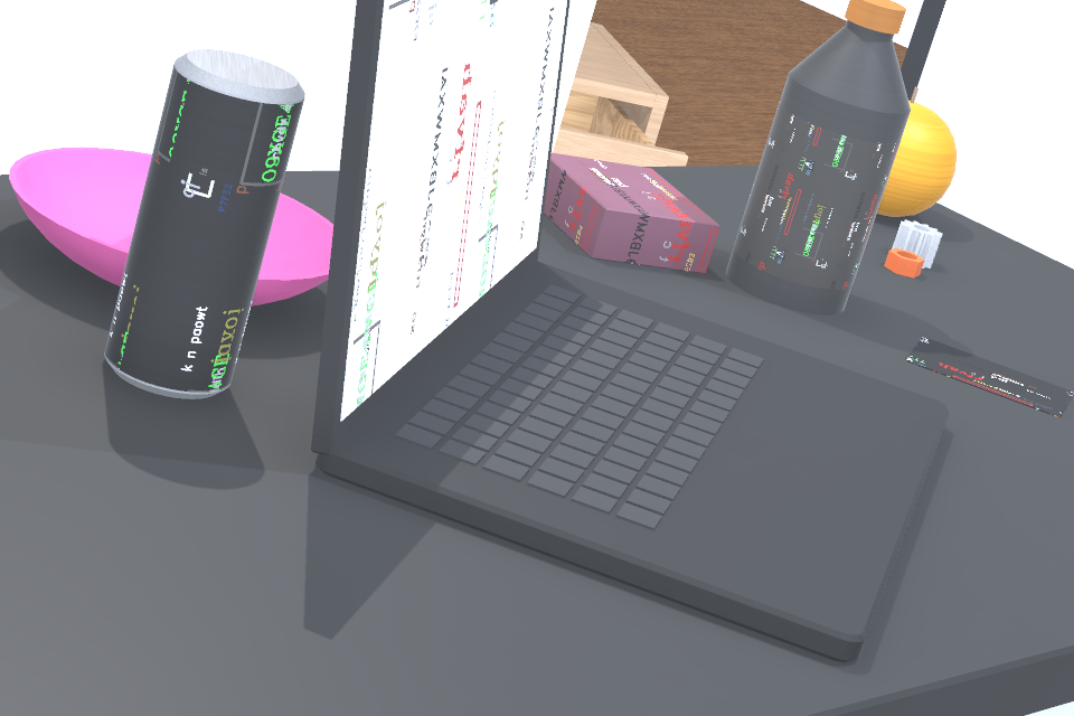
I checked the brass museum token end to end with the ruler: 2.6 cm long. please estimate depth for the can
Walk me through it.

Actual span ≈ 14.0 cm
Endpoints: (161, 393), (245, 55)
Apparent span = √((245 − 161)² + (393 − 55)²) = 348 px
Focal length ≈ 2720 px
Distance = focal length × actual span ÷ apparent span = 2720 × 14.0 ÷ 348 = 109.4 cm
